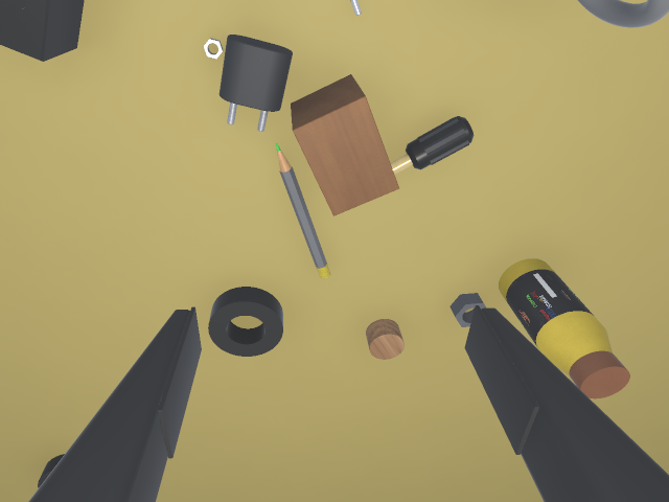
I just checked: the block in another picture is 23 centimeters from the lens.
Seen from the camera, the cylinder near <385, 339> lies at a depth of 37 centimeters.
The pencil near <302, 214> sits 31 centimeters from the camera.
